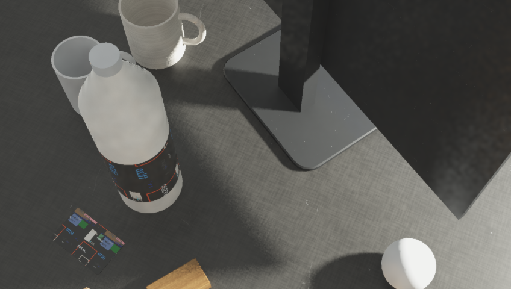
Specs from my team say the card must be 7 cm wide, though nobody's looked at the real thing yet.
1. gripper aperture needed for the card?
5.3 cm
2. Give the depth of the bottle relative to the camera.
69.4 cm
